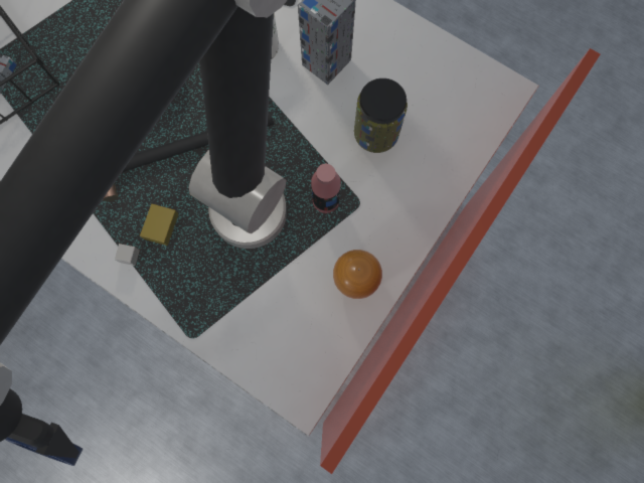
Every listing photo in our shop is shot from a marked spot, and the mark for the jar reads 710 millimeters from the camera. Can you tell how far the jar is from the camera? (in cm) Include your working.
Depth ≈ 71.0 cm (as stated)
There's nothing to calculate: the depth is 71.0 cm.
